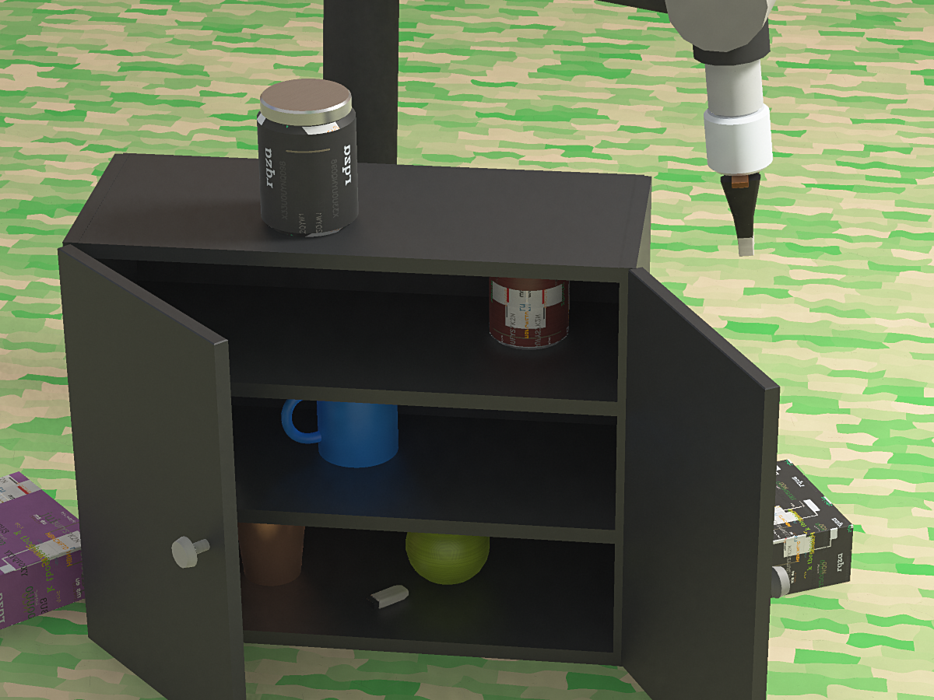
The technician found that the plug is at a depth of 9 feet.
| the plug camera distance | 9 feet |
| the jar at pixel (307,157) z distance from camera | 8 feet |
